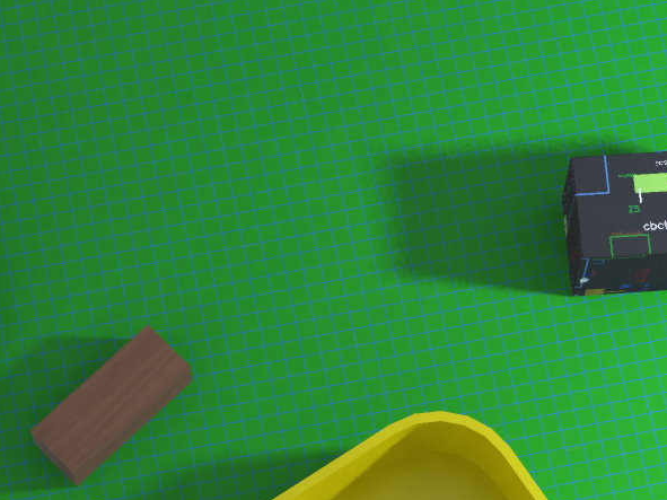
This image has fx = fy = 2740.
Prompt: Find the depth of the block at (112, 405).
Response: Close to 1.7m.

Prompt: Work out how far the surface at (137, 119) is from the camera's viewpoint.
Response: 1.8m.

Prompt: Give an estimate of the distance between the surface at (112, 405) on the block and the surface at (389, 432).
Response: Around 0.2m.

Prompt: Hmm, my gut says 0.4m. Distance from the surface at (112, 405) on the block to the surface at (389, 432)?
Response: The distance is about 0.2m.

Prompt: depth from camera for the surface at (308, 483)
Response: It's about 1.6m away.

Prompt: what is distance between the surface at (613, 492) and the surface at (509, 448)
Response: Around 0.1m.

